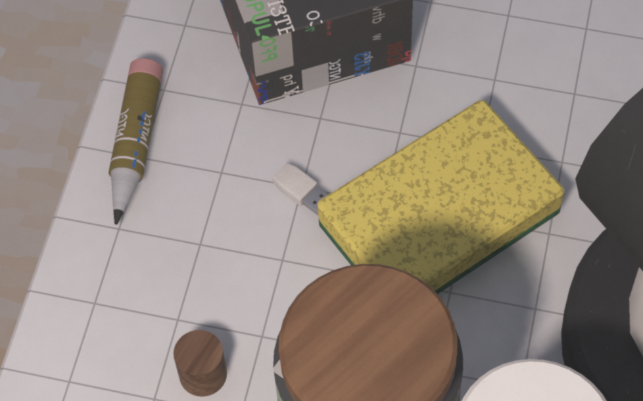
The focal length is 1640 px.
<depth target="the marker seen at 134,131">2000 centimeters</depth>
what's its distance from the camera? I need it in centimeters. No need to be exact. 2000 centimeters can't be right. It looks like about 89 centimeters.
